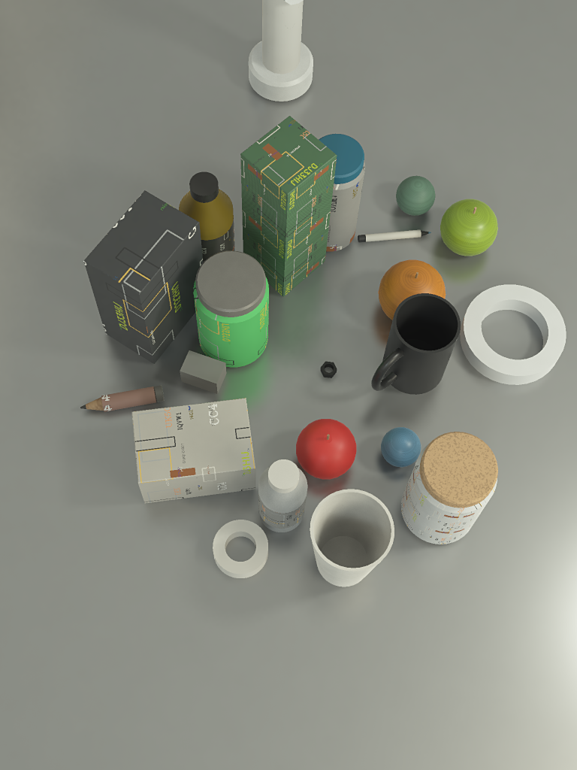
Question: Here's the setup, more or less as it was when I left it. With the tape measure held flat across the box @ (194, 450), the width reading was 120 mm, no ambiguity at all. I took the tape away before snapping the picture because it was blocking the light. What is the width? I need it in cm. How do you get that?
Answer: Physical span = 12.0 cm (given)
Answer: 12.0 cm
